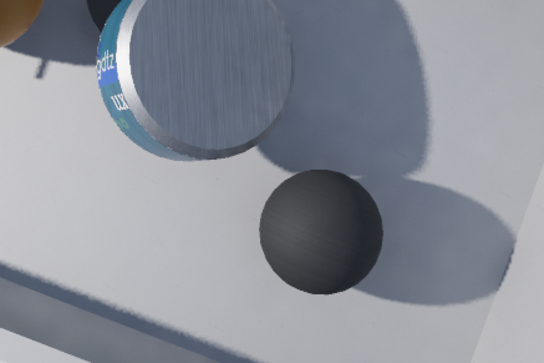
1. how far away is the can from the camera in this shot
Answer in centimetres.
It's about 37.4 centimeters away.
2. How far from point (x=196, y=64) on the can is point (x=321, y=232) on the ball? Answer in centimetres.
I'd say 9.1 centimeters.
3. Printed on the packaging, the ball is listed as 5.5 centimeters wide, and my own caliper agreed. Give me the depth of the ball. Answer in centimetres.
38 centimeters from the camera.
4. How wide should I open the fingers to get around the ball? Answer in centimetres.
5.5 centimeters wide.
